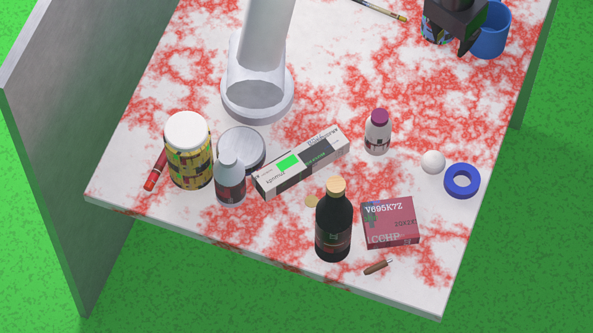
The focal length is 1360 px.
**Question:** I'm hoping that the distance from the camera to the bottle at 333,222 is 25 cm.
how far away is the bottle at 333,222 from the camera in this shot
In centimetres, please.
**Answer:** 213 cm

